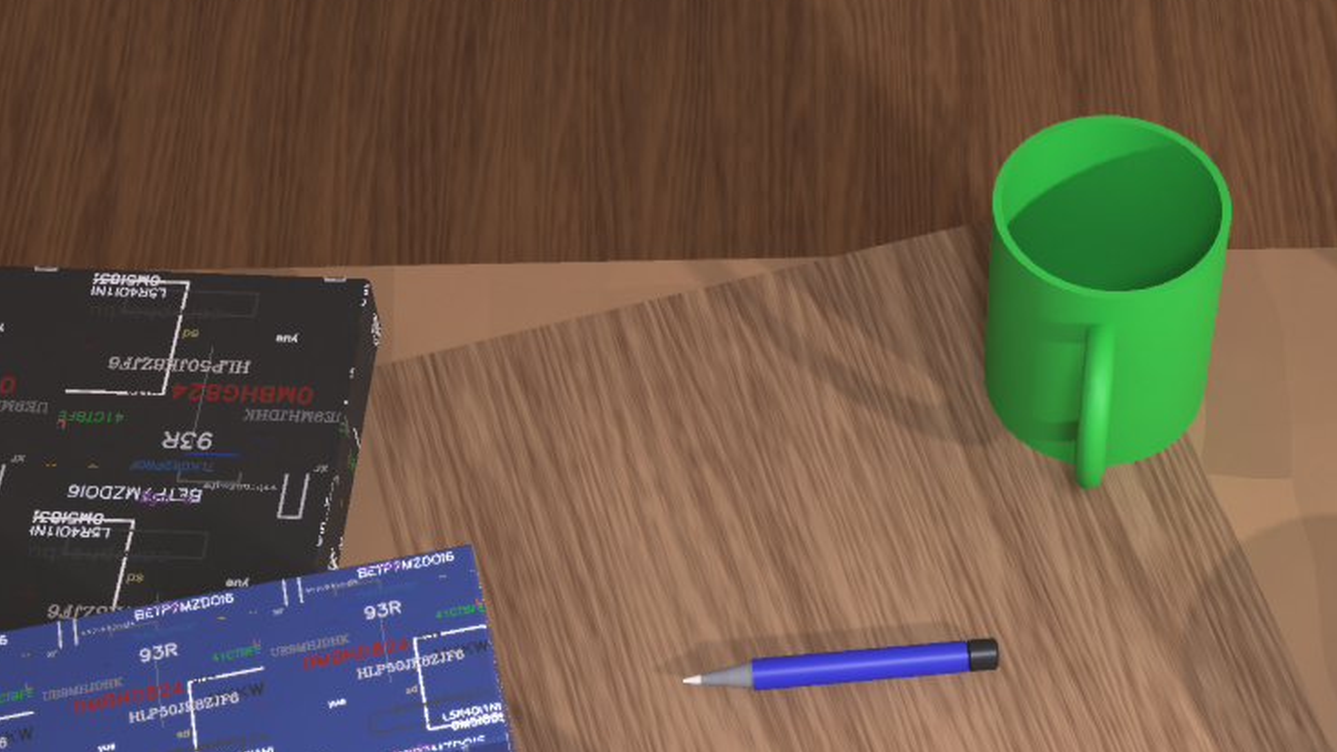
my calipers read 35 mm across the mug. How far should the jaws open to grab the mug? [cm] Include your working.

Real span = 3.5 cm (given)
Answer: 3.5 cm
